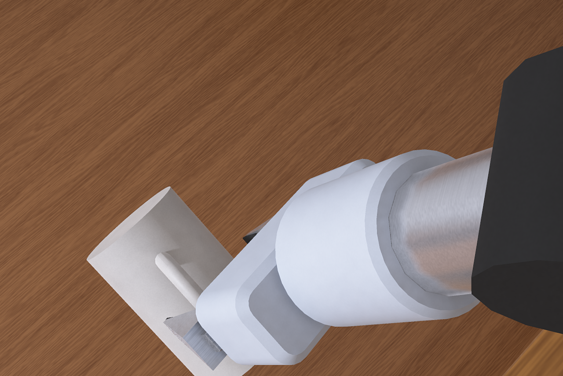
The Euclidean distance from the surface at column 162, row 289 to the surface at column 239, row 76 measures 120 cm.
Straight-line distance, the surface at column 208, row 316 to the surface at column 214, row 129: 124 cm.
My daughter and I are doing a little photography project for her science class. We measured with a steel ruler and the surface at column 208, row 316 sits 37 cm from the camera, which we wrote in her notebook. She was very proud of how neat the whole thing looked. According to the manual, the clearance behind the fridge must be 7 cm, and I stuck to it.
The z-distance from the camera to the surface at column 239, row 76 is 167 cm.
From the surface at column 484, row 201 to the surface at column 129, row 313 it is 129 cm.
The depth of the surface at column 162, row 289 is 49 cm.
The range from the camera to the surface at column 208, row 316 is 37 cm.
